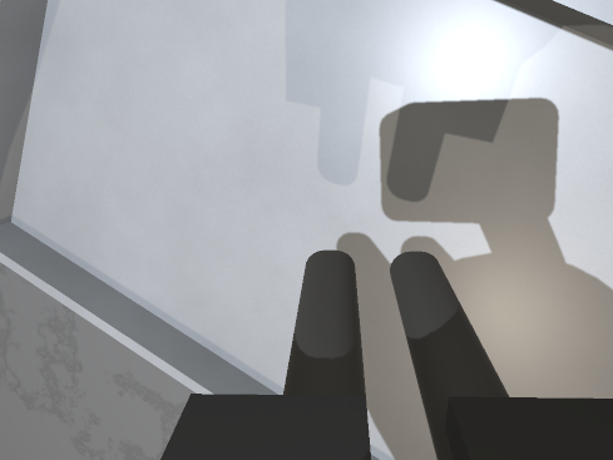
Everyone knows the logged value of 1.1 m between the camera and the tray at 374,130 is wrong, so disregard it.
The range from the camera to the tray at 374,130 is 0.13 m.
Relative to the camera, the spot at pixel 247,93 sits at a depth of 0.14 m.
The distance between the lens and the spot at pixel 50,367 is 0.24 m.
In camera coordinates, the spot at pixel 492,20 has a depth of 0.11 m.
